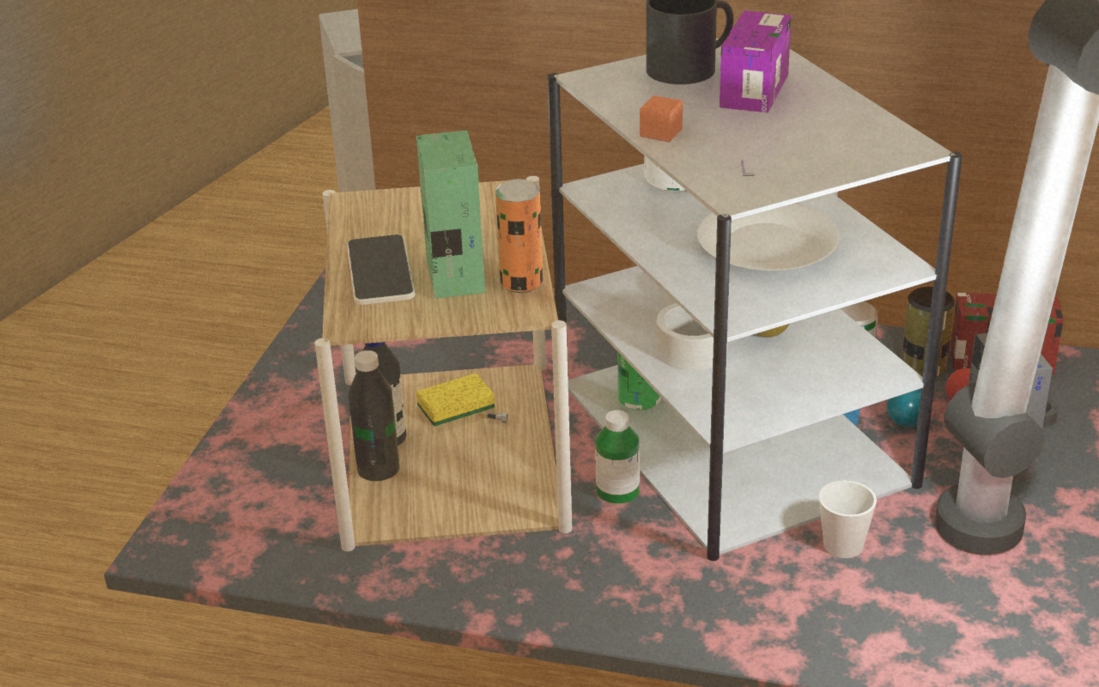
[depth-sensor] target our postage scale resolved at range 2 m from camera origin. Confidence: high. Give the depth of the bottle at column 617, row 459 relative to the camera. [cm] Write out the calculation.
Actual span ≈ 5.6 cm
Edges: (596, 457), (639, 457)
Apparent span = 639 - 596 = 43 px
Focal length ≈ 1640 px
Depth = focal length * actual span / apparent span = 1640 * 5.6 / 43 = 213.6 cm
